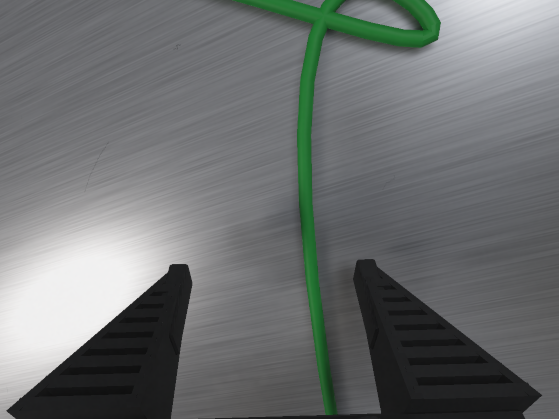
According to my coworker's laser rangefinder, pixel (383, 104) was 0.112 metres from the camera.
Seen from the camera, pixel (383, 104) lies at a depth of 0.112 metres.
